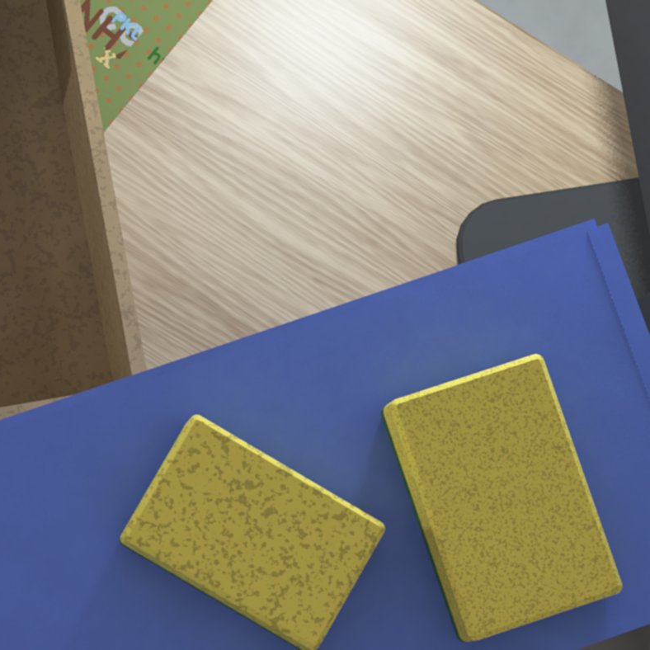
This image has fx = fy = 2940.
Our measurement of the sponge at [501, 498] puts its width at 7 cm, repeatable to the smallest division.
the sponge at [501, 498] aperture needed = 7 cm.
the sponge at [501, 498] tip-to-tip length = 10.3 cm.
